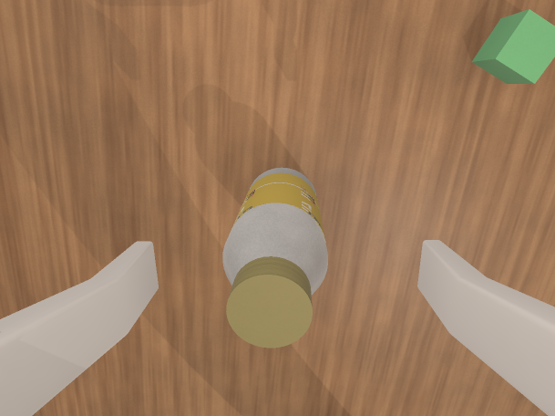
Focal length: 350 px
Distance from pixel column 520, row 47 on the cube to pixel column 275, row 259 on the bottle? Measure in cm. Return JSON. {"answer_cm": 16.7}
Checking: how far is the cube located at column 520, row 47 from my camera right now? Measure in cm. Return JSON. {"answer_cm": 17.6}
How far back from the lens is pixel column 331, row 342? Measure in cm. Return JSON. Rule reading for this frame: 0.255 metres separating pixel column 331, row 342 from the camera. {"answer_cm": 25.5}
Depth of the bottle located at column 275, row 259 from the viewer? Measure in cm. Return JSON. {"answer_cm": 11.9}
